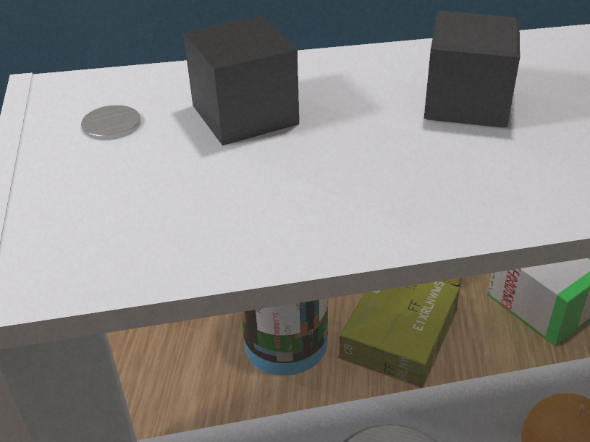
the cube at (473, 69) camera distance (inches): 11.3
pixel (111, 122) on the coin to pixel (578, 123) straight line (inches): 7.6
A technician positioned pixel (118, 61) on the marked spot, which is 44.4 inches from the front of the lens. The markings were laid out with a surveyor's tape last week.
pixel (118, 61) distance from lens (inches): 44.4
